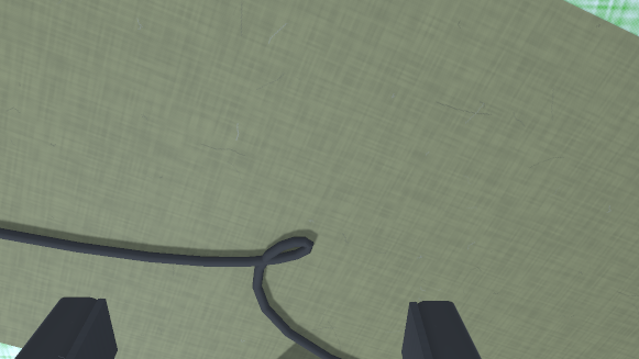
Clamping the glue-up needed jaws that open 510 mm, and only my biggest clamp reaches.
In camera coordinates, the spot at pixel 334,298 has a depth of 266 mm.
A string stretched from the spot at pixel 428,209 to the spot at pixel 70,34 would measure 179 mm.
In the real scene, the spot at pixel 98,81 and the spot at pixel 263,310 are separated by 141 mm, point to point.
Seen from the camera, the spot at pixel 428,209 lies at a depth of 241 mm.
